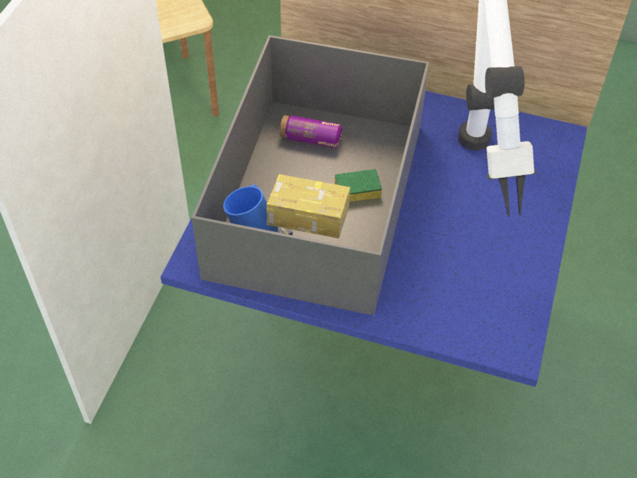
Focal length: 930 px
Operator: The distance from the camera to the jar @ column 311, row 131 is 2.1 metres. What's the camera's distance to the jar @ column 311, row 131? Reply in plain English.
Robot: 2.1 metres.
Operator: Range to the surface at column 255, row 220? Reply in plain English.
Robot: The camera is 1.8 metres from the surface at column 255, row 220.
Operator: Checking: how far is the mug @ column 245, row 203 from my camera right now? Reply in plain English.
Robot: It's 1.87 metres away.
